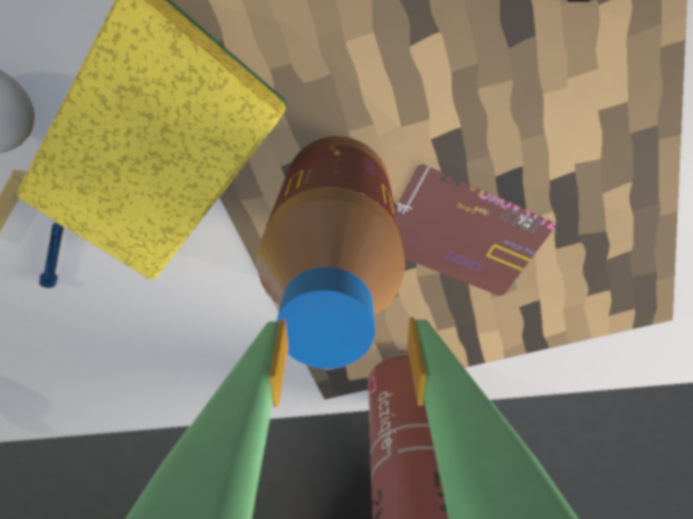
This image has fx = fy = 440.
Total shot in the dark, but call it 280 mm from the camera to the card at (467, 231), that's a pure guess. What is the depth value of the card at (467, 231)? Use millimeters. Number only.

245

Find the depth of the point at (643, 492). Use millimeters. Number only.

1898

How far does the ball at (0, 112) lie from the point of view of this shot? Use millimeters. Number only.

188

